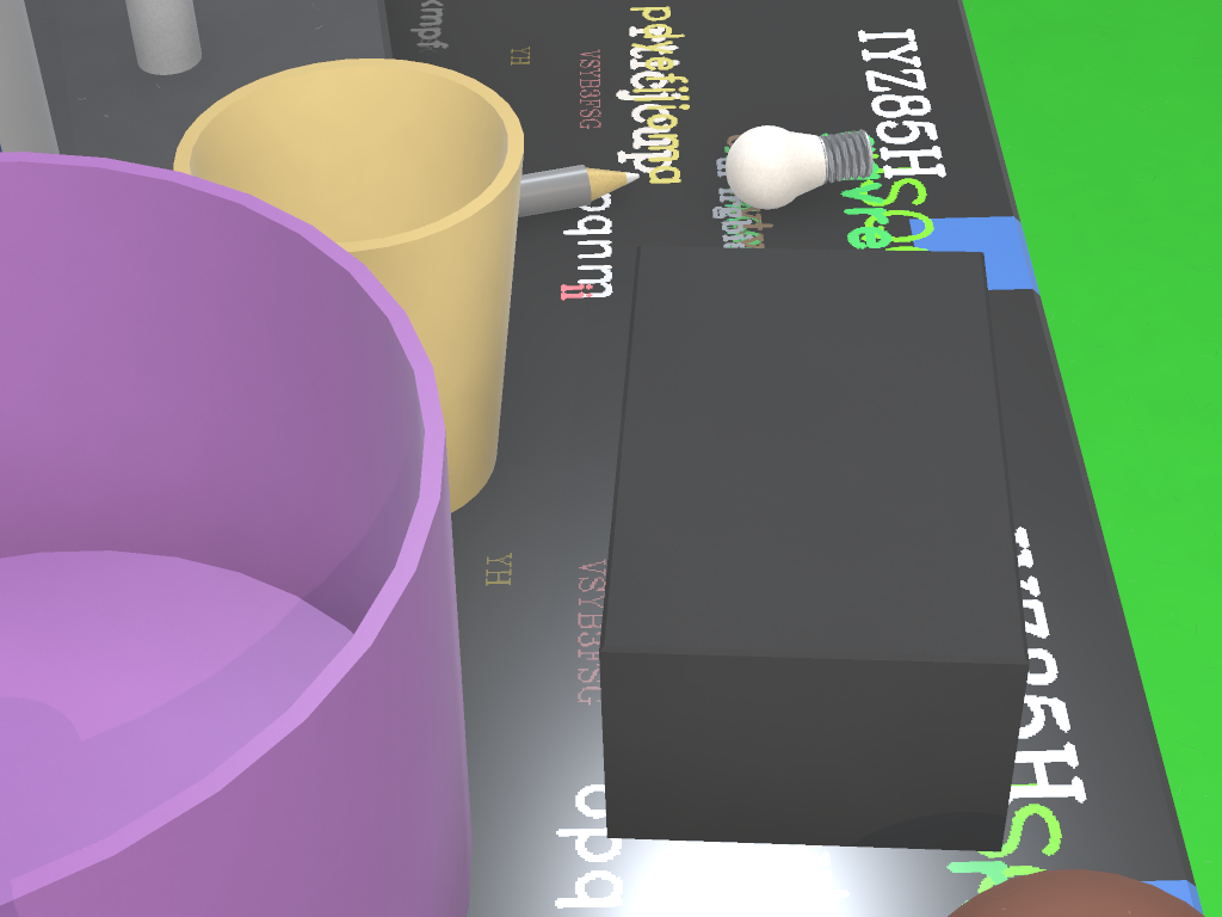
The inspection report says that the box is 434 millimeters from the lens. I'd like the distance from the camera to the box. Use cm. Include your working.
Depth ≈ 43.4 cm (given)
Answer: 43.4 cm
